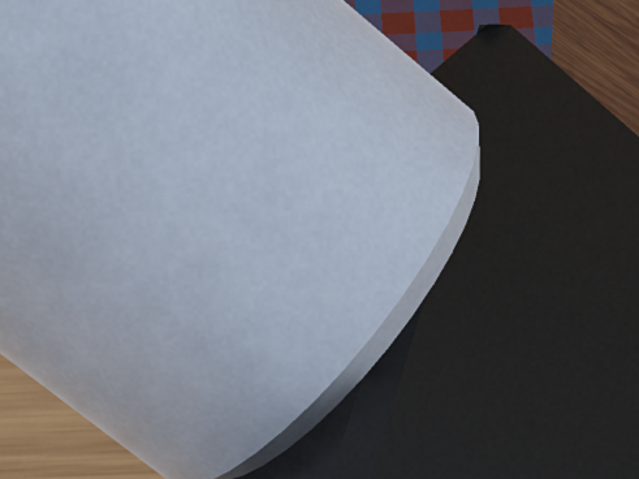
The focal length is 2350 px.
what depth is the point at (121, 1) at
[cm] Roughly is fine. about 22 centimetres
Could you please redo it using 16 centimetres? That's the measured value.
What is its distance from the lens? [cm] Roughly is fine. 16 centimetres
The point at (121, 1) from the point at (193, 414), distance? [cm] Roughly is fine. about 3 centimetres
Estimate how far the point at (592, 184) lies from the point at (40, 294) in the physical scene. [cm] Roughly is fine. about 6 centimetres
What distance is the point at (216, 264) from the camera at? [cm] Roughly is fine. about 16 centimetres
